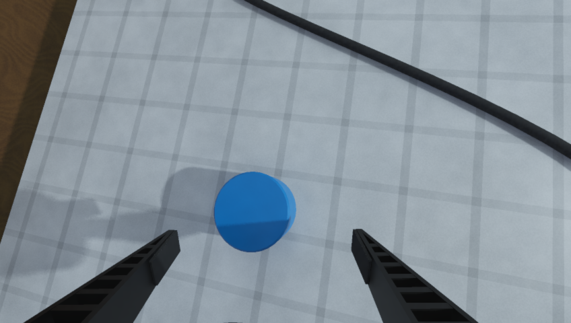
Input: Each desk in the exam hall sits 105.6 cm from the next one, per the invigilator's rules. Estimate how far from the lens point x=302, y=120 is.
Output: 16.6 cm
